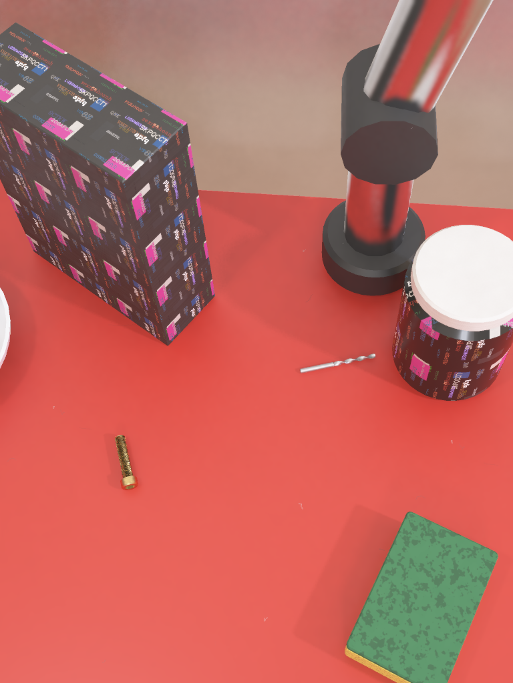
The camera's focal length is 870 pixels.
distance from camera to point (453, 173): 88 centimeters.
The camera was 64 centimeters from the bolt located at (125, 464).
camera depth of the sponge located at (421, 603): 56.2 centimeters.
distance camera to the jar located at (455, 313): 56.3 centimeters.
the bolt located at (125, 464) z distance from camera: 64 centimeters.
